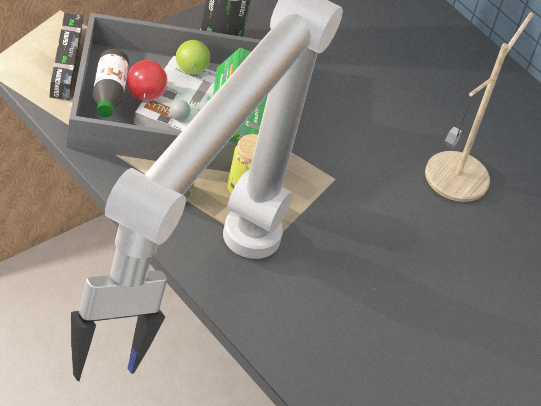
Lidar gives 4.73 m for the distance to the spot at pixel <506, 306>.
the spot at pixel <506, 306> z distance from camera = 4.73 m.
